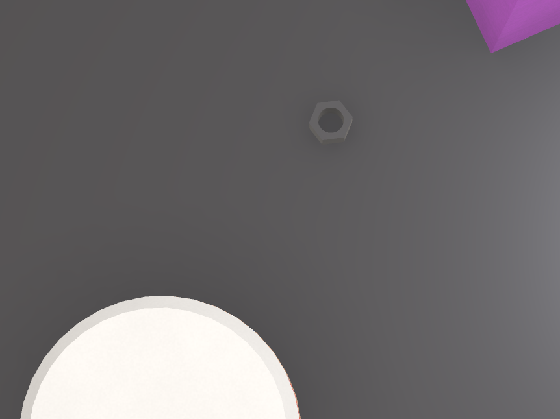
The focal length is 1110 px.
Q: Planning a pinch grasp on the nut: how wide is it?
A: The nut: about 1.3 cm.
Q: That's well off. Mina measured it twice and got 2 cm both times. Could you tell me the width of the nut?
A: From what you told me, 2 cm.
